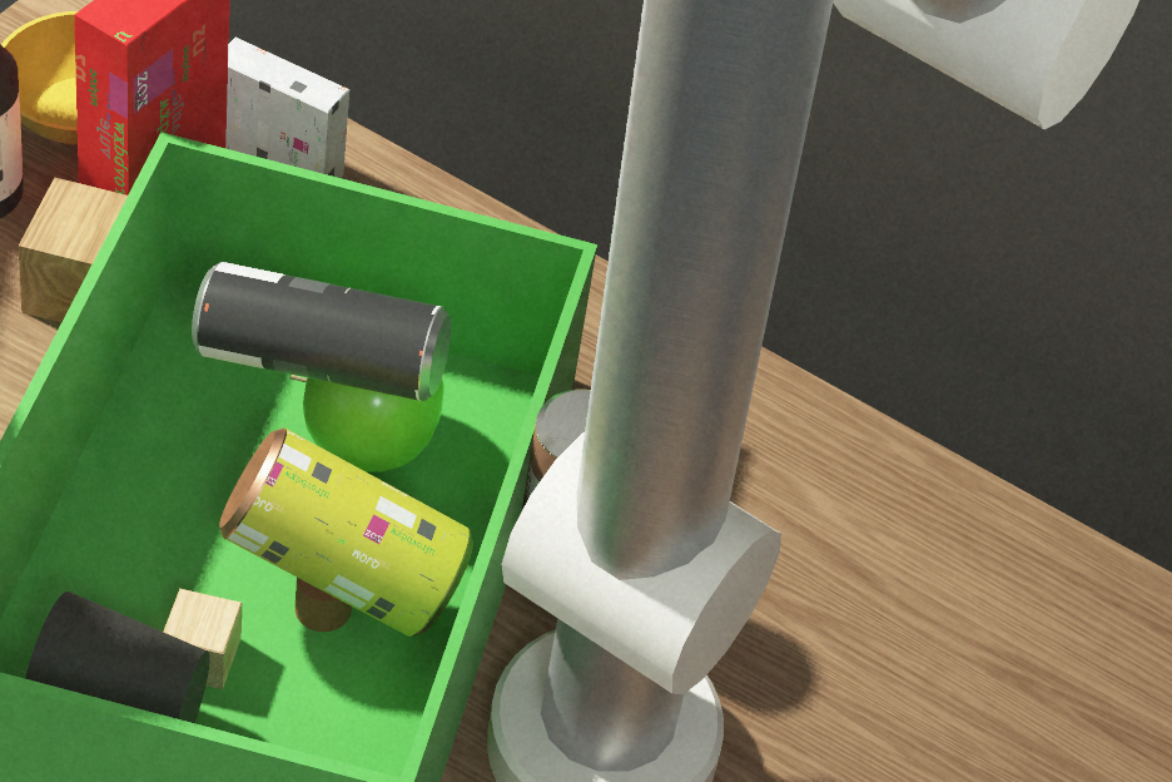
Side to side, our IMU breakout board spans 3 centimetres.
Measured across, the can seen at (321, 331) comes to 5 centimetres.
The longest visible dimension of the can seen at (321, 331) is 14 centimetres.
